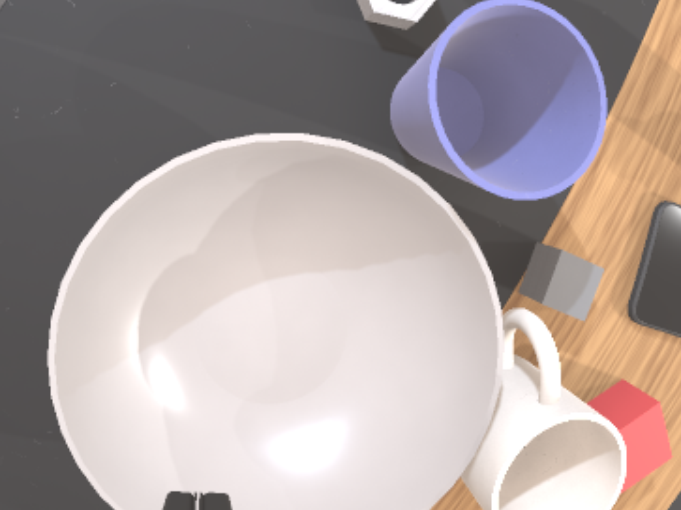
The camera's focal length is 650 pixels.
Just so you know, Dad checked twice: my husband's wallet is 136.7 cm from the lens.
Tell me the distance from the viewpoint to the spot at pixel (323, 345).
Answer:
33.7 cm
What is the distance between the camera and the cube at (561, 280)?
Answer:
32.7 cm
